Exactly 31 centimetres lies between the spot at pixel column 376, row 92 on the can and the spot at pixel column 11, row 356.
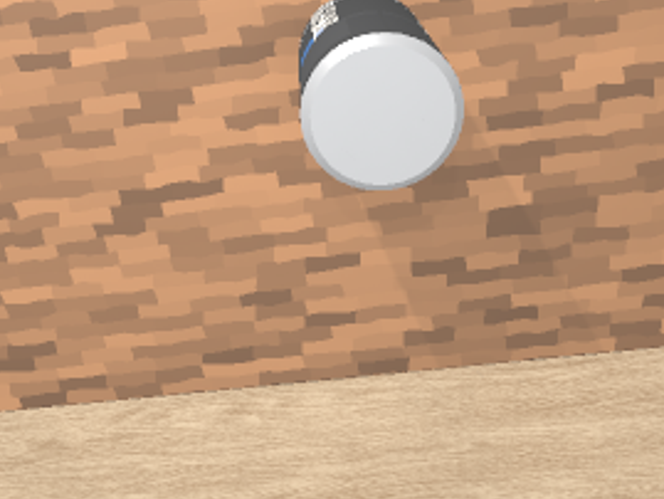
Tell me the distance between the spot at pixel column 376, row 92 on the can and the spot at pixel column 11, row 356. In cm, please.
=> 31
